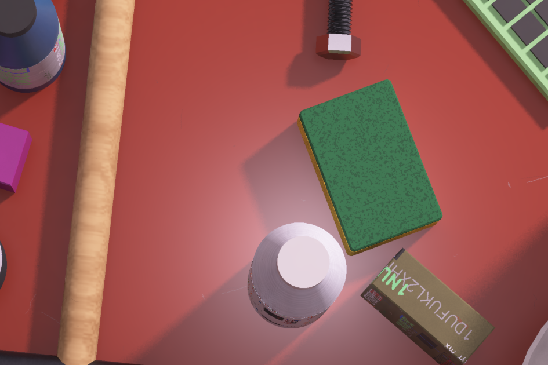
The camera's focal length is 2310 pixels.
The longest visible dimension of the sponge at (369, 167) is 0.3 ft.
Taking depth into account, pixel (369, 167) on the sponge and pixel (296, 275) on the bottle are 0.5 ft apart.
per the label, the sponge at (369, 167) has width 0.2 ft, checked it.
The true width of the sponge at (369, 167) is 0.2 ft.
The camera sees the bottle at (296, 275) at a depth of 4.1 ft.
